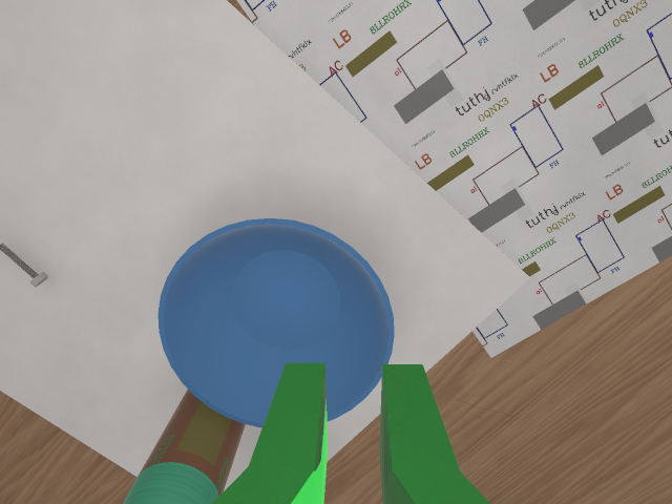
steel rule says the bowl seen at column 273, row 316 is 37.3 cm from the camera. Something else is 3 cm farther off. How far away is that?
40.3 cm.
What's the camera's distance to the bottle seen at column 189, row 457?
Approx. 30 cm.
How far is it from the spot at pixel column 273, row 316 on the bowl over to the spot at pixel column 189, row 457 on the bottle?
Approx. 12.2 cm.
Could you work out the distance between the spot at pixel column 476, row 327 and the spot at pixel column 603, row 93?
Approx. 20.1 cm.
